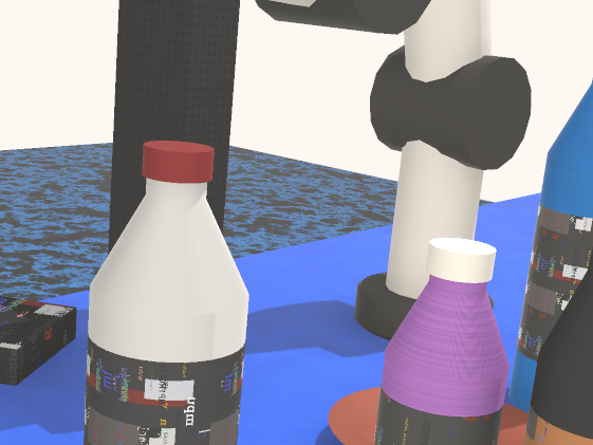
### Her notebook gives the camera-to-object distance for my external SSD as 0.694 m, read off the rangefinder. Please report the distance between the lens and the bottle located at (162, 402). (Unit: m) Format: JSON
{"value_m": 0.421}

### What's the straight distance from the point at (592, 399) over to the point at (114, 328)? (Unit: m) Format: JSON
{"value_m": 0.197}

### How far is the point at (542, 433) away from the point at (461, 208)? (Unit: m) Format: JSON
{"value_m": 0.446}

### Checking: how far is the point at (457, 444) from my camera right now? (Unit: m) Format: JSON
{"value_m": 0.446}

